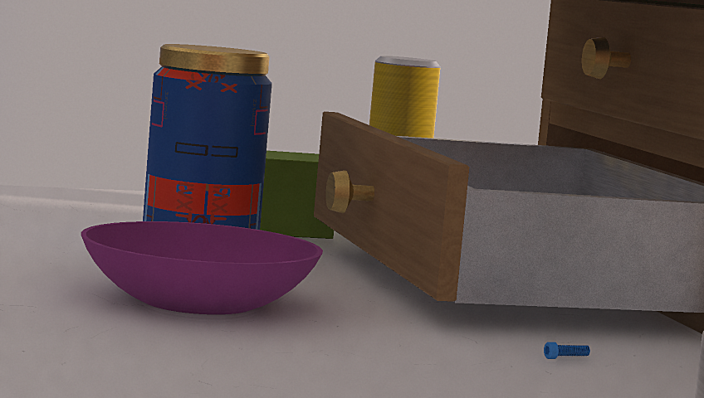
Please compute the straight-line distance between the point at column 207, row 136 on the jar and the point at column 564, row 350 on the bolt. Around 31.7cm
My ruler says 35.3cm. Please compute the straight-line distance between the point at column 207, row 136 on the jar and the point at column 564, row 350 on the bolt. 35.3cm
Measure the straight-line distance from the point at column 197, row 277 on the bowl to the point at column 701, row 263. Around 33.5cm
